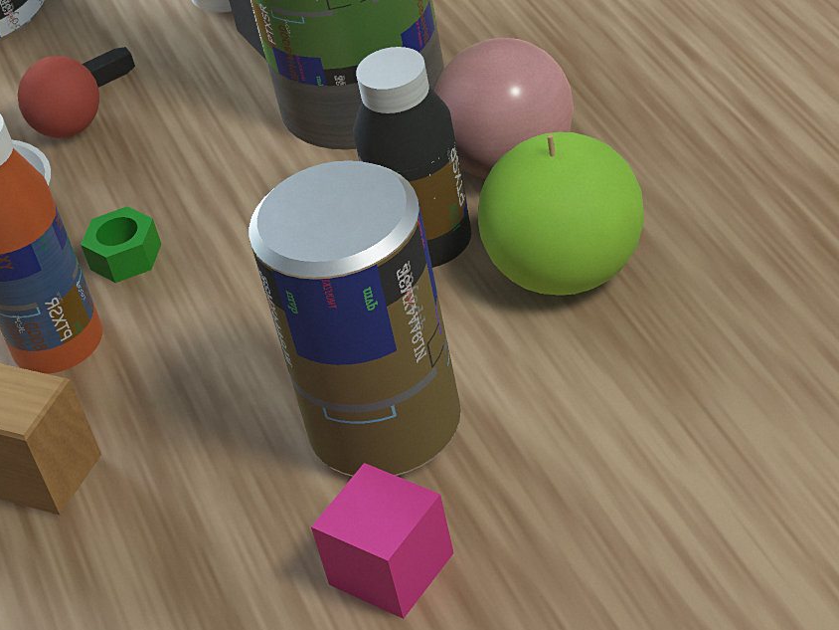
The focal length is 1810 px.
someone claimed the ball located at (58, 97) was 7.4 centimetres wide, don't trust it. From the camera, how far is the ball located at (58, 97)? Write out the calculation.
Real size ≈ 4.2 cm
Opposite edges: (18, 97), (98, 97)
Apparent size = 98 - 18 = 80 px
Distance = focal length · real size / apparent size = 1810 · 4.2 / 80 = 95.0 cm
